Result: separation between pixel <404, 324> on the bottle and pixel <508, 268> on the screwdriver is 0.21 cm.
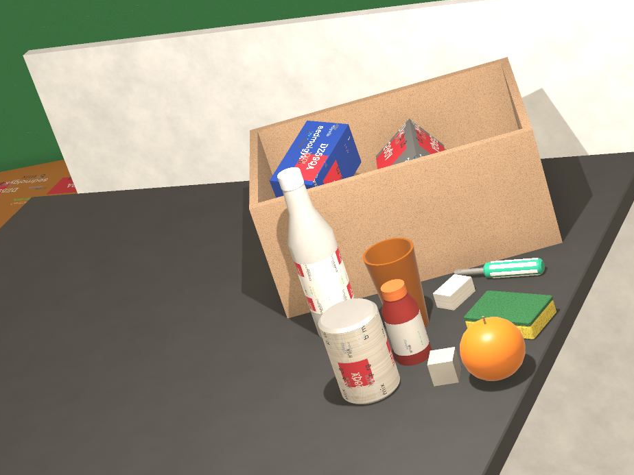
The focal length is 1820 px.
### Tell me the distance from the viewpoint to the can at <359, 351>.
2.15 metres

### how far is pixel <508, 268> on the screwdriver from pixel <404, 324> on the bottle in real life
0.21 cm can't be right. It looks like about 0.21 metres.

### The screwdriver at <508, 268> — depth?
2.35 metres

